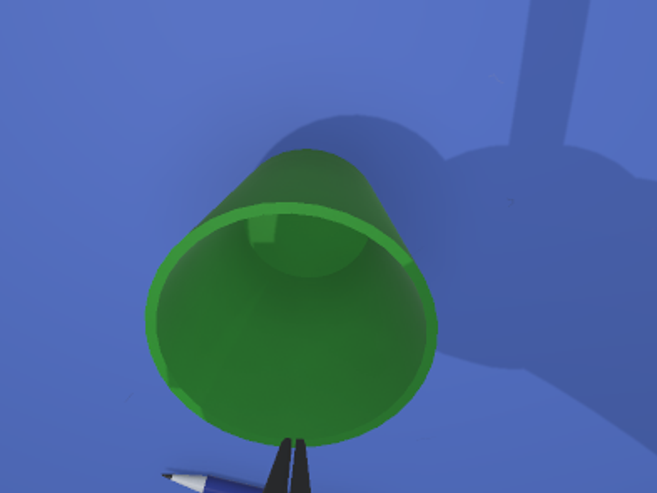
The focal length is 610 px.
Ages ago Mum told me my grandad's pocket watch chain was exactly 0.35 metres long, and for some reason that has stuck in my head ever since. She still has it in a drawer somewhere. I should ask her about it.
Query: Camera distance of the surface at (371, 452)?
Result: 0.289 metres
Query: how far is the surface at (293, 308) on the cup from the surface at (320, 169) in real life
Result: 0.062 metres
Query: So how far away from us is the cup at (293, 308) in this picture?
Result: 0.228 metres
